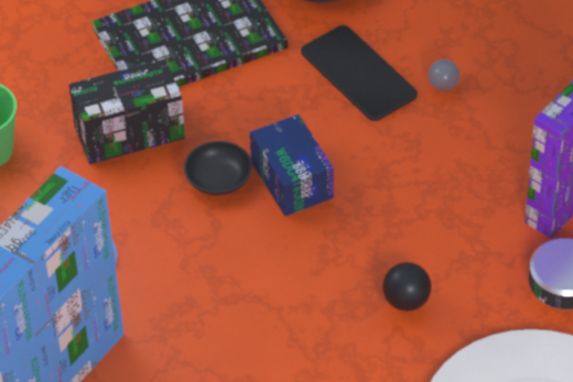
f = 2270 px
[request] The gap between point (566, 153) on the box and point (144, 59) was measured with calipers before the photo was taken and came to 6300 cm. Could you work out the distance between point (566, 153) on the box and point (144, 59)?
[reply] I think there's been a mix-up: it looks like 59 cm, not 6300 cm.
